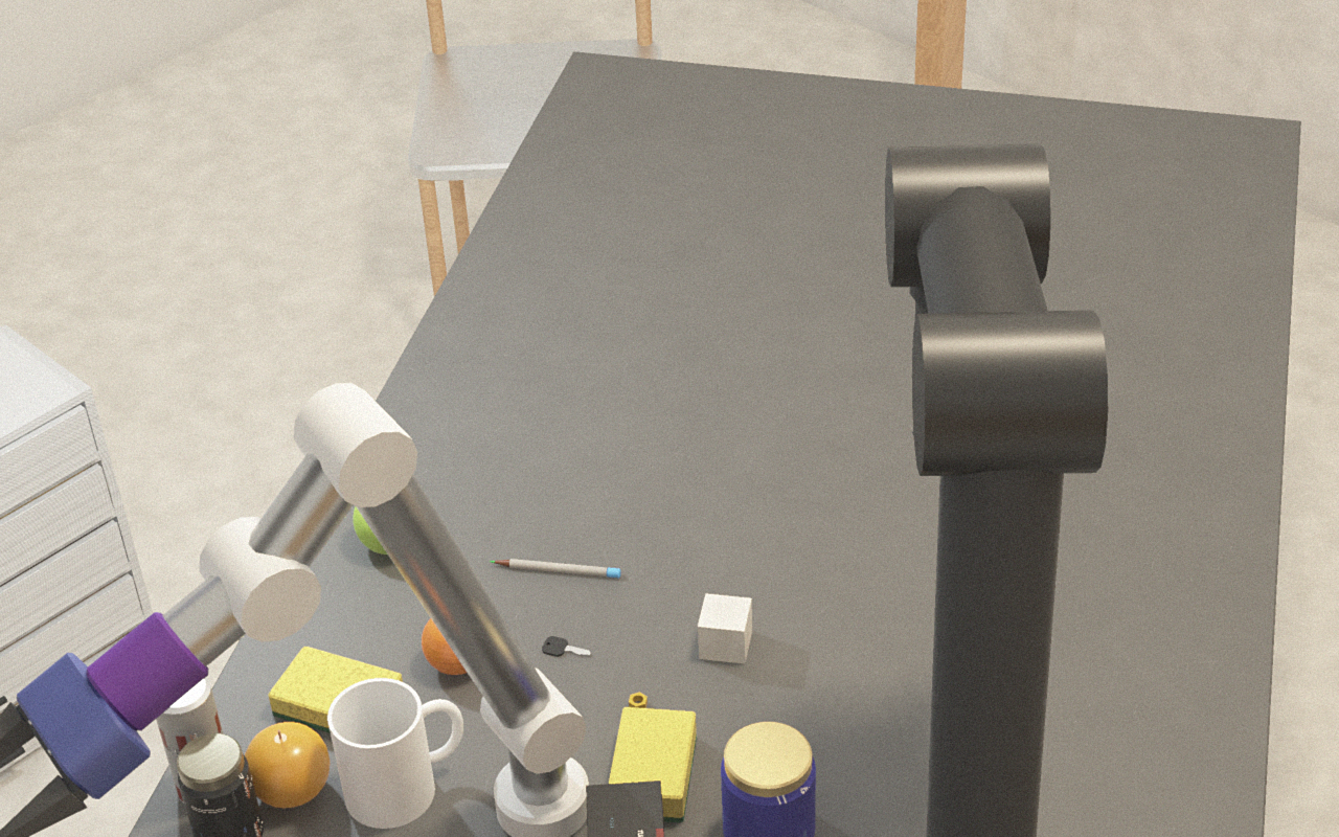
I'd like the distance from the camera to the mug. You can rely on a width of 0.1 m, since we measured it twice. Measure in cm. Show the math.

Real span ≈ 10.0 cm (as stated)
Edges: (331, 732), (432, 773)
Span in the image = √((432 - 331)² + (773 - 732)²) = 109 px
Focal length ≈ 2110 px
Depth = focal length × real span / span in the image = 2110 × 10.0 / 109 = 193.6 cm
